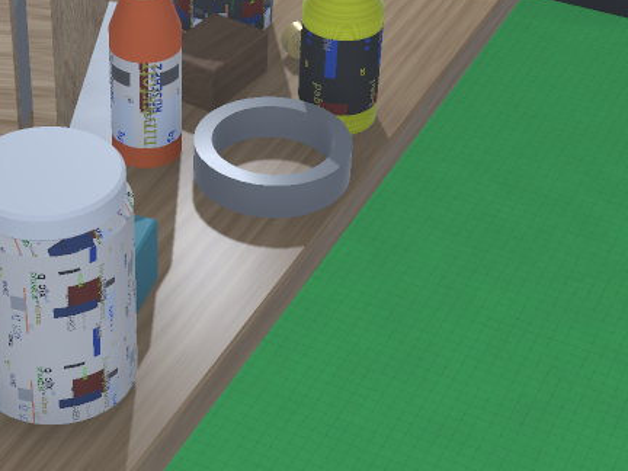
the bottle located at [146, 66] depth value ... 905 mm.
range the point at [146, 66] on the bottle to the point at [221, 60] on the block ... 101 mm.
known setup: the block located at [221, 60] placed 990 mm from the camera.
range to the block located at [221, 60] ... 990 mm.
